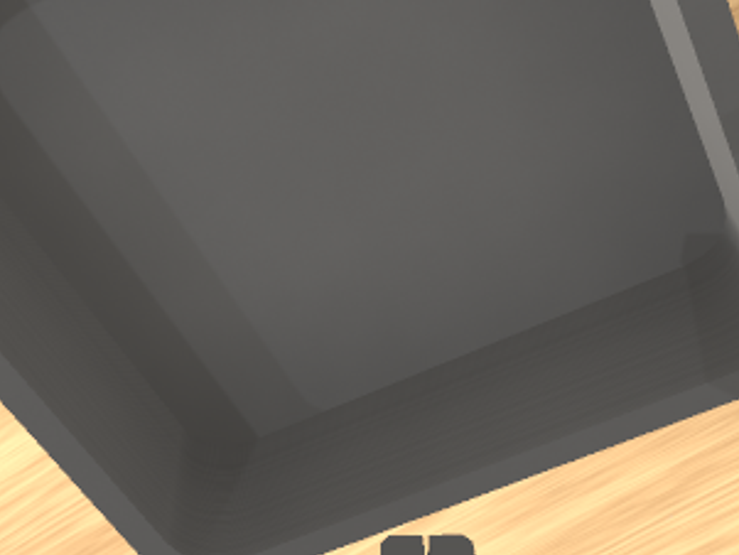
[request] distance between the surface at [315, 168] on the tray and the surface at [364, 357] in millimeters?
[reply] Approx. 47 mm.
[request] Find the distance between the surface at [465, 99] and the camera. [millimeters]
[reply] Approx. 209 mm.
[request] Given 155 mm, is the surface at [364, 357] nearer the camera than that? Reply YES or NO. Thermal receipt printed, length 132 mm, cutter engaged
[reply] NO.
